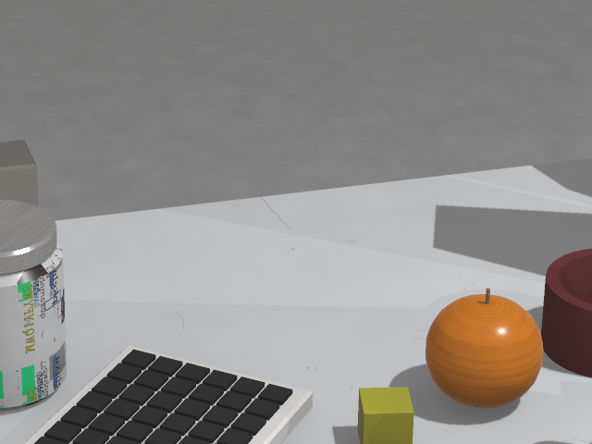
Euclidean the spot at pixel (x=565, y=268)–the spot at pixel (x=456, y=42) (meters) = 2.6
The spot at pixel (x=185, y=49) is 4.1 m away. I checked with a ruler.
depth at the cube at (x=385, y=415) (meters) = 1.34
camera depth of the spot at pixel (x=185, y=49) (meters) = 4.1
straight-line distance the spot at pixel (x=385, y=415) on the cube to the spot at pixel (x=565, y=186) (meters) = 0.42
